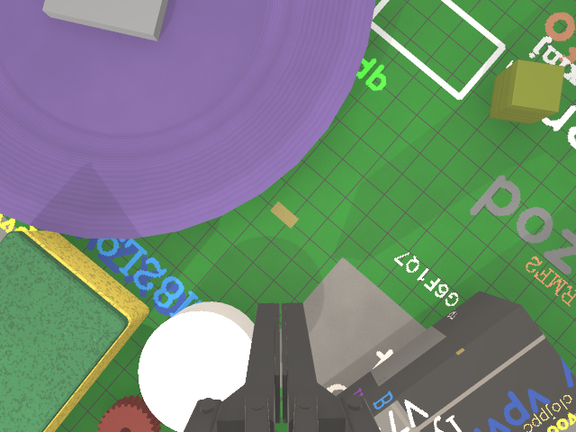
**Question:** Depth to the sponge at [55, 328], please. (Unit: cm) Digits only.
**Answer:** 17.2

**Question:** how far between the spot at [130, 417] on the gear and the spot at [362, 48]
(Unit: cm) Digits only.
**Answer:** 22.1

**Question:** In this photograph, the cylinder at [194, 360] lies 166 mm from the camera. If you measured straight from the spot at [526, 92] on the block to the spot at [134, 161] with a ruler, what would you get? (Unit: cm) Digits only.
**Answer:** 18.5

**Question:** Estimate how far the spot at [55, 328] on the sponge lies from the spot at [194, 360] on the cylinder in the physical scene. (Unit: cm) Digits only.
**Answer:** 6

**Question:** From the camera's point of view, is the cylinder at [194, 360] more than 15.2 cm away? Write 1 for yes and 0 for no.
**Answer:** 1

